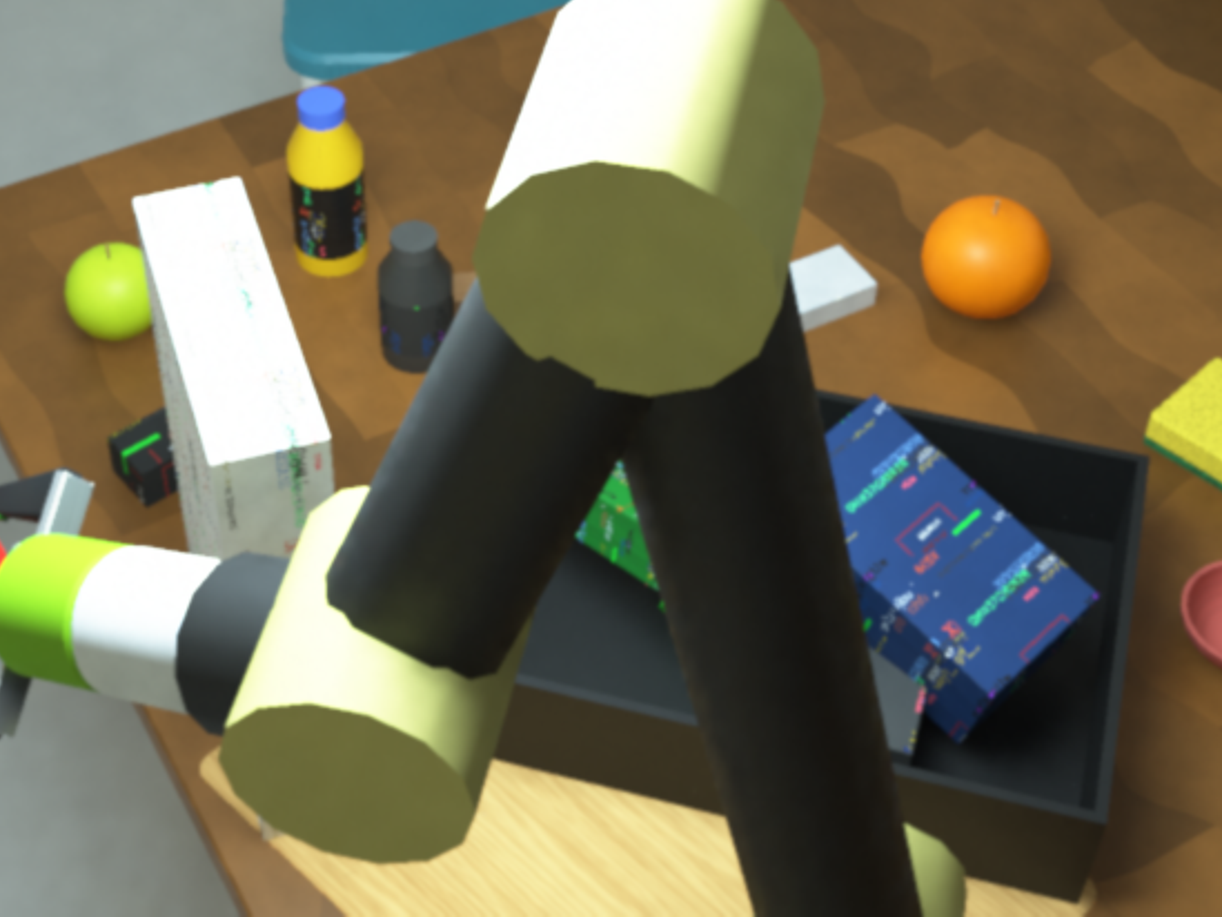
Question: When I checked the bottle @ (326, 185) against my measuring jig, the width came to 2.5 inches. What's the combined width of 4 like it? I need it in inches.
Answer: 10

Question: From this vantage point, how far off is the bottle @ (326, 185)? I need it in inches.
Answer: 73.8

